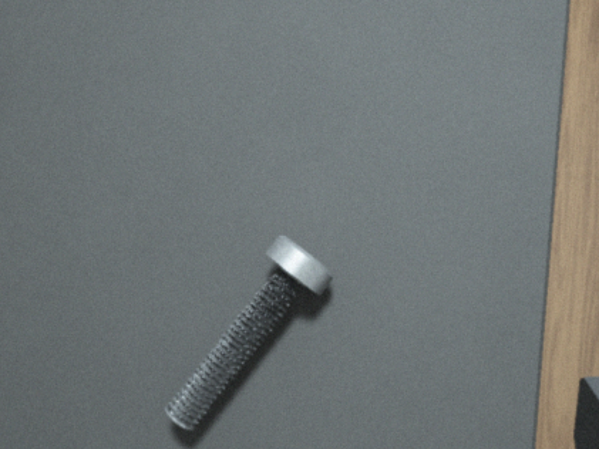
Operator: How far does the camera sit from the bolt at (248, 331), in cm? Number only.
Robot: 29.7
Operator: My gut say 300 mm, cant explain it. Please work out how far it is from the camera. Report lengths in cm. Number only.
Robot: 29.7
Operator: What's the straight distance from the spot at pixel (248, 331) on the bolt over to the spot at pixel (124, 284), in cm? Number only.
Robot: 7.2
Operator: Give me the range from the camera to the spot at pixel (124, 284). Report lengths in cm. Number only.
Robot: 33.3
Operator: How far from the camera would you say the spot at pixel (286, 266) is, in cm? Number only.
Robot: 29.1
